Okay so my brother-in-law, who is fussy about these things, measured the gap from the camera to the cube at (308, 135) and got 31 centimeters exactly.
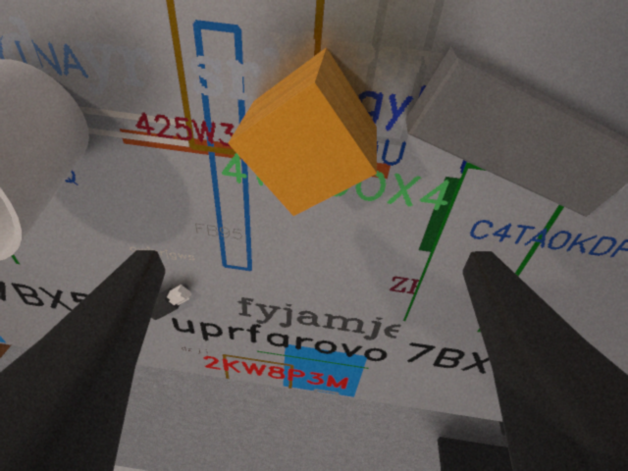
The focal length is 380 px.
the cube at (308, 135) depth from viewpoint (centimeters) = 31
